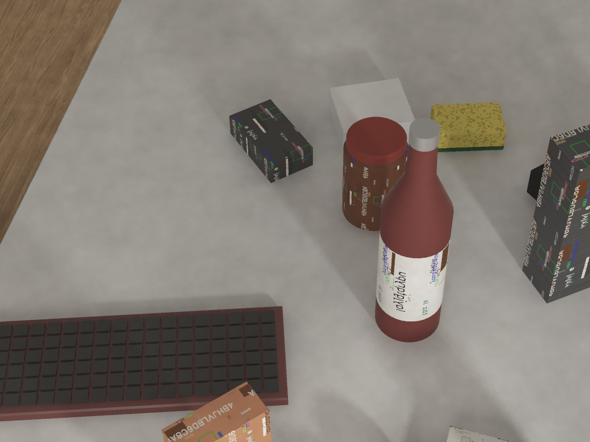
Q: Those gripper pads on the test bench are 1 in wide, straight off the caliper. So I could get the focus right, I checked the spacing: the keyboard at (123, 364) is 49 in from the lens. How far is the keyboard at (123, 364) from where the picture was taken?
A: Using the given value, 49 in.
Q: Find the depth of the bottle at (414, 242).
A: Depth: 45.2 in.
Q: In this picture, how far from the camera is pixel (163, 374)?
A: 48.6 in from the camera.
